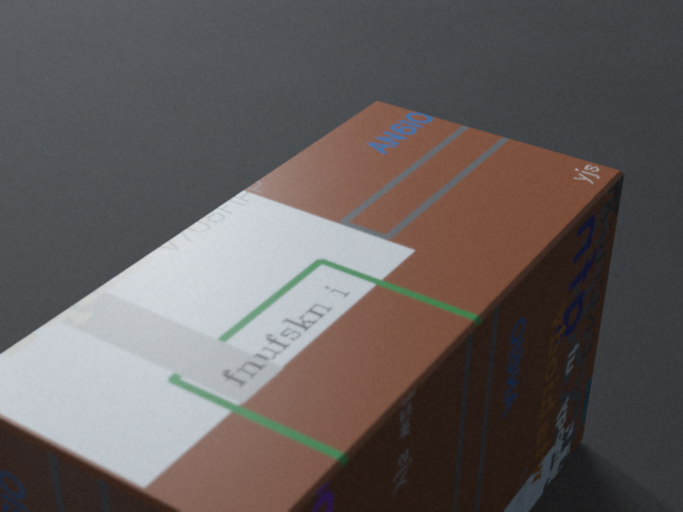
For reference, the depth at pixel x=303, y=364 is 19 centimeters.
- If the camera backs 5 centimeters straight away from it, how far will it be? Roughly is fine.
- 24 centimeters
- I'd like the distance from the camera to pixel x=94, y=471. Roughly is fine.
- about 17 centimeters
